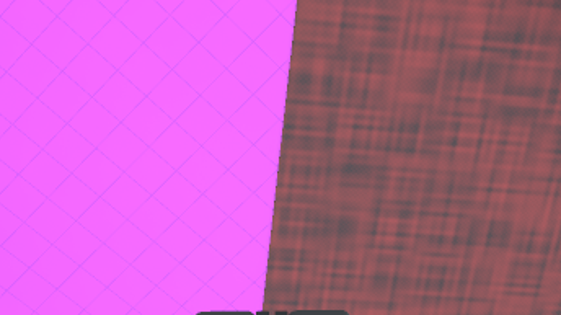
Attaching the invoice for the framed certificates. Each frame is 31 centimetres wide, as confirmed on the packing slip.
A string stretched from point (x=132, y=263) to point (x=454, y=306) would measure 15.7 centimetres.
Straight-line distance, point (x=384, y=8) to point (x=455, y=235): 11.4 centimetres.
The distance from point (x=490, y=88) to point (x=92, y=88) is 17.3 centimetres.
